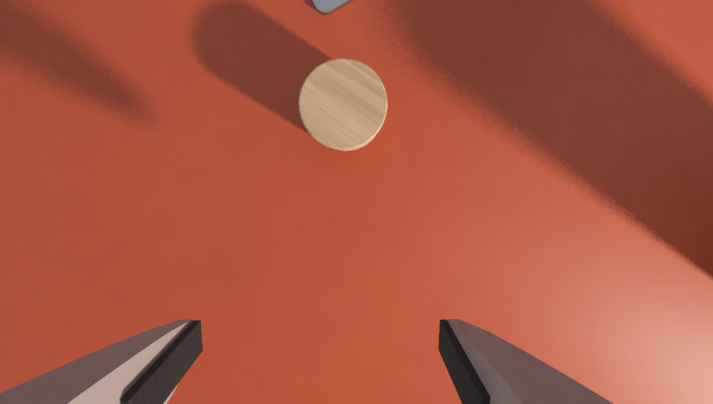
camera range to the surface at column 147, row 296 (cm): 19
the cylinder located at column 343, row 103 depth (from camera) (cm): 14
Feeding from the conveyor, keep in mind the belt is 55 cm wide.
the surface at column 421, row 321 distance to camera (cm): 19
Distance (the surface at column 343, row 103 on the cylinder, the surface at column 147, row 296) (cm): 16
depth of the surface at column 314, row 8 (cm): 17
